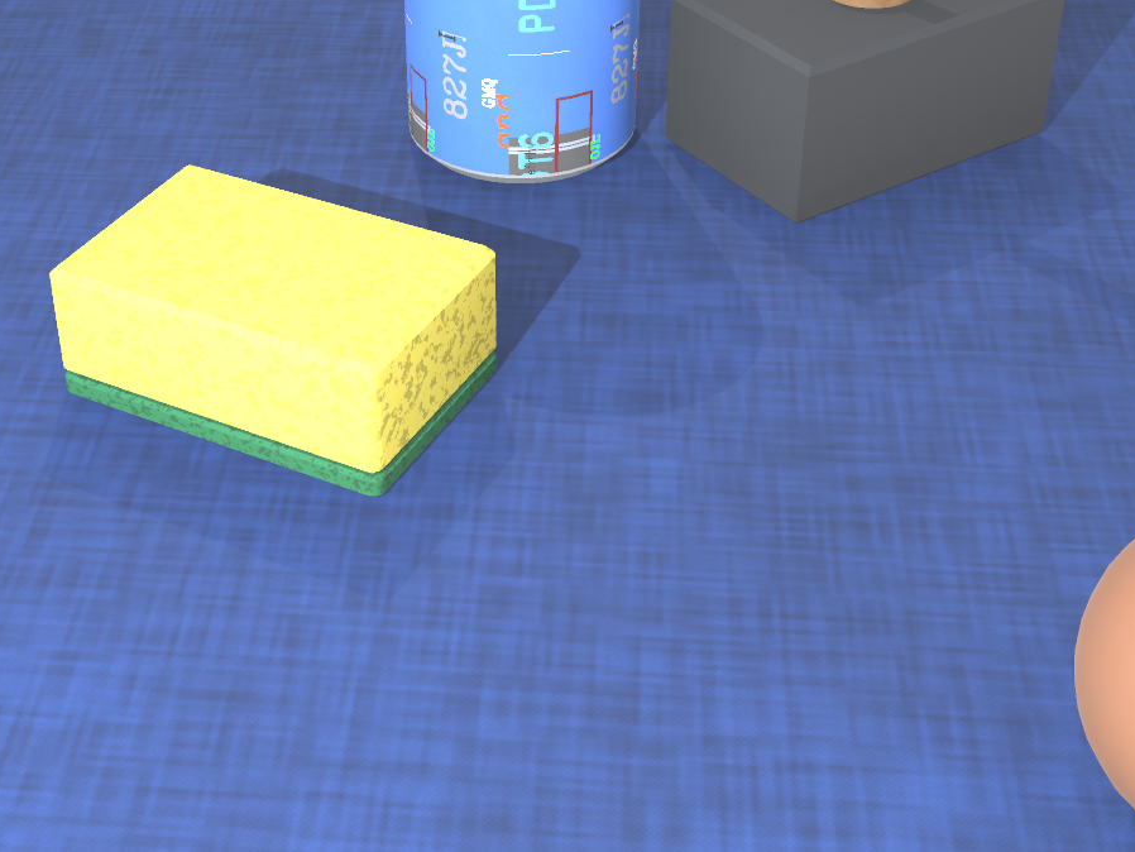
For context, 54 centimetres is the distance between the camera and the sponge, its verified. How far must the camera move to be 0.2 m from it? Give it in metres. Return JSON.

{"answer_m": 0.34}

